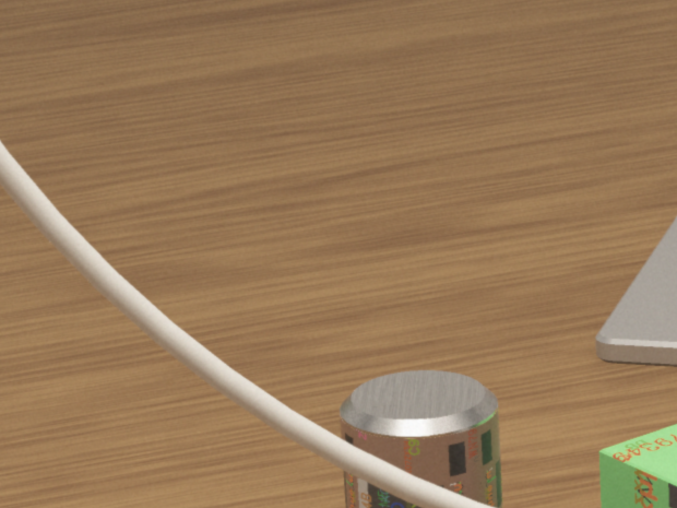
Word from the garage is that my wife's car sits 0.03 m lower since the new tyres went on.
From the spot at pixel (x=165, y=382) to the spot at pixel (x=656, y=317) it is 0.23 m.
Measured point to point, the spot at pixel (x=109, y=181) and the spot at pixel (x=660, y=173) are 0.3 m apart.
